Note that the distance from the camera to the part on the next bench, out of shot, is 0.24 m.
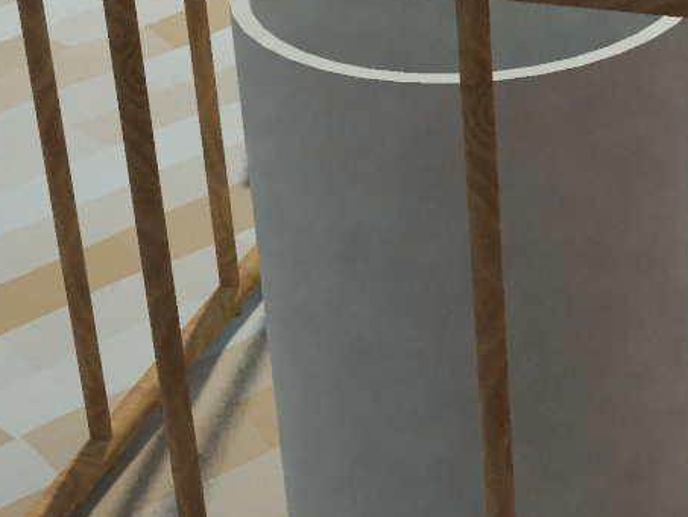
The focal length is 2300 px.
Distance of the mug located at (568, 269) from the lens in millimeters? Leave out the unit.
352

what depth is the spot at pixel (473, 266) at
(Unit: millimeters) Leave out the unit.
313

